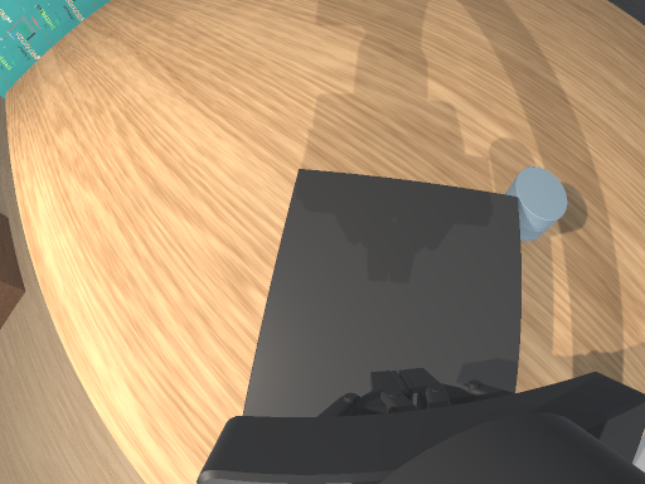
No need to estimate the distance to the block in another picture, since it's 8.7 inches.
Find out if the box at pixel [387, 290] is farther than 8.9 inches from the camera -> No.
